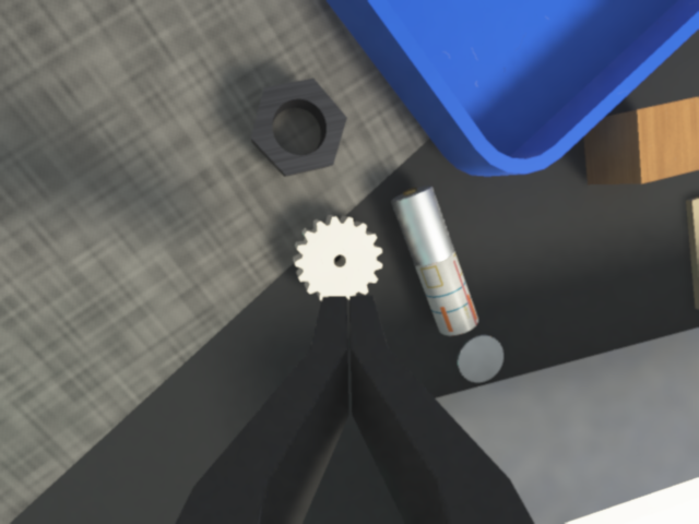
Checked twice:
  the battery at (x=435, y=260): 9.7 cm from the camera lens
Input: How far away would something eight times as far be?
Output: 77.6 cm
